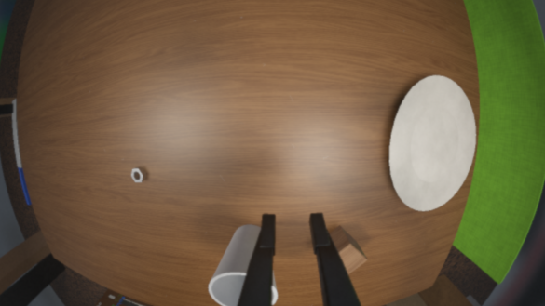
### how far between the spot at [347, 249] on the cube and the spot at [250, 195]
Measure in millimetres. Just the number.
138

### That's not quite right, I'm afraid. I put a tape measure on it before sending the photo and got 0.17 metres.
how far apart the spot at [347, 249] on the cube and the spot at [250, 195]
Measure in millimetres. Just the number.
170

